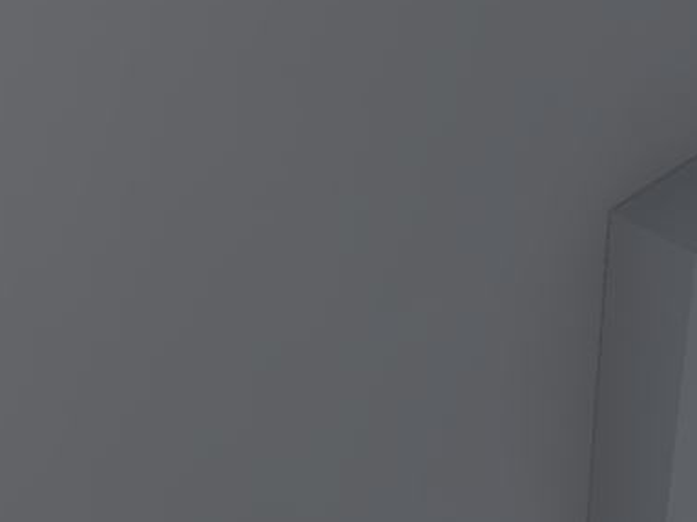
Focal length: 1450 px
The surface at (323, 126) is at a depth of 26.3 cm.
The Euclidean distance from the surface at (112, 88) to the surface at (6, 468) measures 6.7 cm.
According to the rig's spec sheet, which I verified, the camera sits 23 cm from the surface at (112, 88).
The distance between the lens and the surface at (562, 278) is 34.6 cm.
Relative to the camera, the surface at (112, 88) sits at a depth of 23 cm.
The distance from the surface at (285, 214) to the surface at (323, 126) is 1.8 cm.
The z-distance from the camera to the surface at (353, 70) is 26.6 cm.
